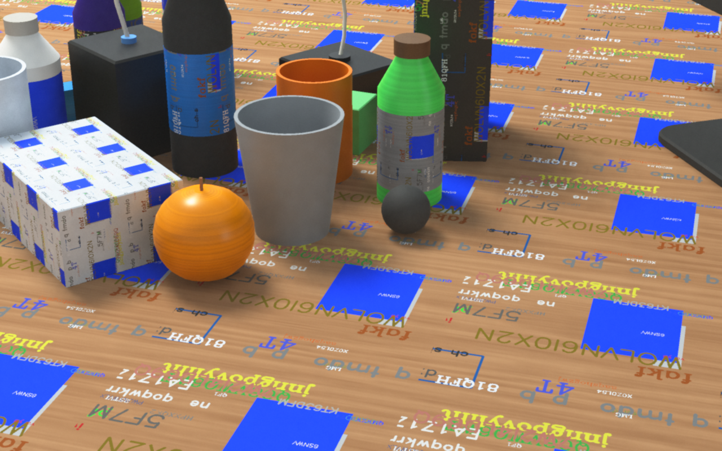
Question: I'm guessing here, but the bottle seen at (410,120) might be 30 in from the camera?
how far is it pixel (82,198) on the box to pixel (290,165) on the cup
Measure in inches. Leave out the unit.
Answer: 6.2

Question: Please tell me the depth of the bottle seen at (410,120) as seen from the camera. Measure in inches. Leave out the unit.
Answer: 39.7

